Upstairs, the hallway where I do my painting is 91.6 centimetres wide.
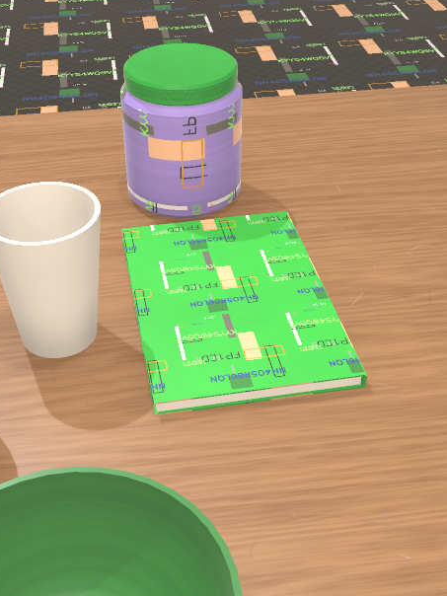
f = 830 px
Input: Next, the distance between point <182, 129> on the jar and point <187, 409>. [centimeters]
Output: 21.2 centimetres.
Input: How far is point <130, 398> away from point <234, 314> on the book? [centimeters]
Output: 8.9 centimetres.
